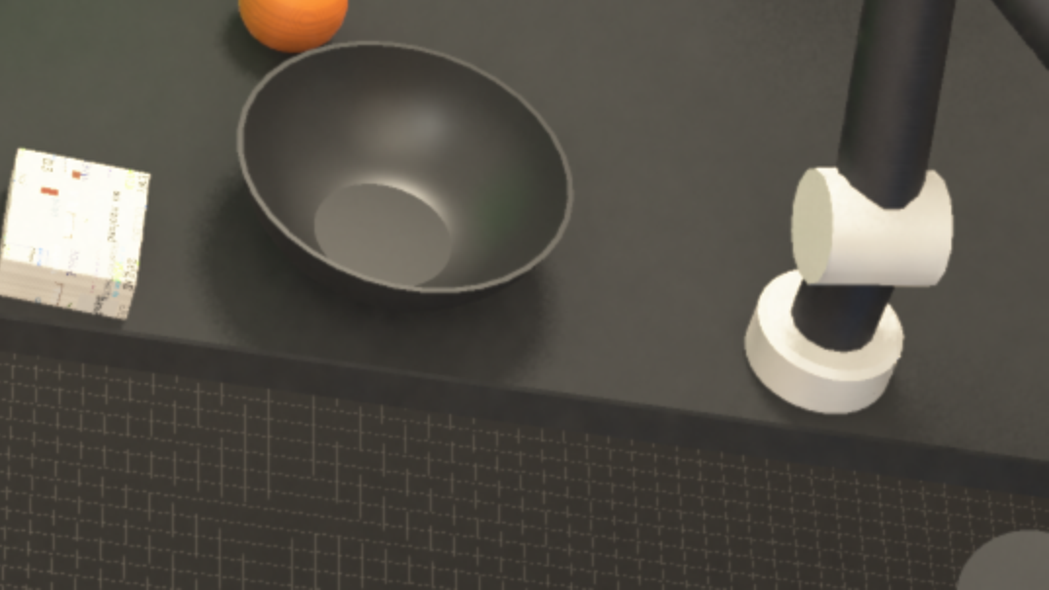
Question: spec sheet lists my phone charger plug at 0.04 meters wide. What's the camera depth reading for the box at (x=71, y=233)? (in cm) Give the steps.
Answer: Physical size ≈ 7.3 cm
Edges: (4, 220), (139, 247)
Size in the image = √((139 - 4)² + (247 - 220)²) = 138 px
Focal length ≈ 5210 px
Depth = focal length · physical size / size in the image = 5210 · 7.3 / 138 = 275.6 cm
